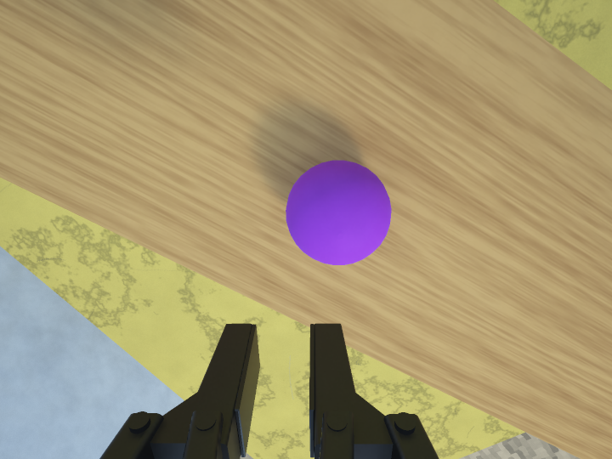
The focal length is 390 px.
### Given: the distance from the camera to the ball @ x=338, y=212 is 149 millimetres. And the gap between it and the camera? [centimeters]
14.9

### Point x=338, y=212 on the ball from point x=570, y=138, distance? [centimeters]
11.9

